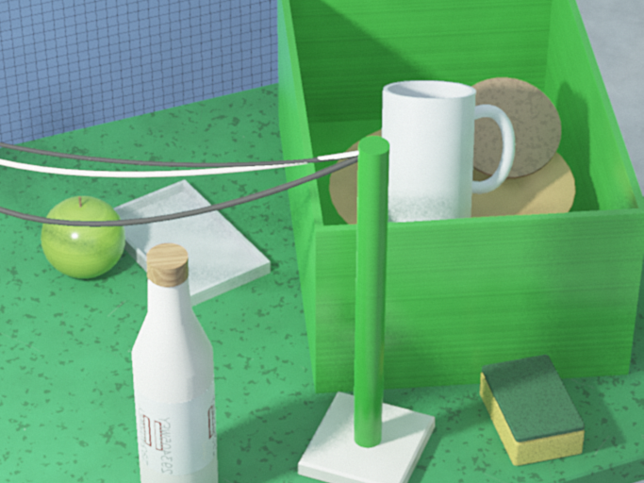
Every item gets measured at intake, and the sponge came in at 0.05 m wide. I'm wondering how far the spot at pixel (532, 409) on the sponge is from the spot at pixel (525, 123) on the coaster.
It comes to 0.23 m.

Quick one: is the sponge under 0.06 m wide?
Yes

